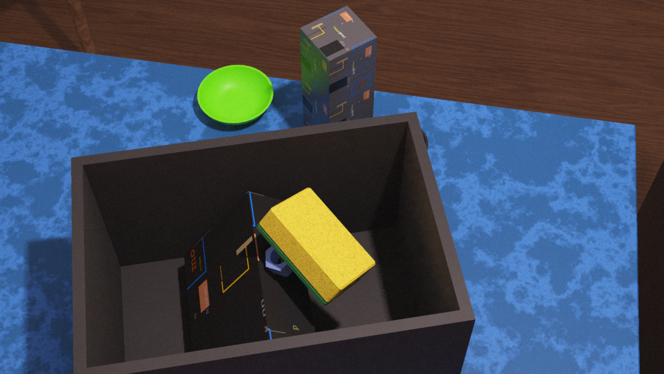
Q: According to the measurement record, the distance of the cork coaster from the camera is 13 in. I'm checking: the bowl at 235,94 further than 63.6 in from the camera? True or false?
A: False
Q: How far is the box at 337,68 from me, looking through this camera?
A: 44.5 in
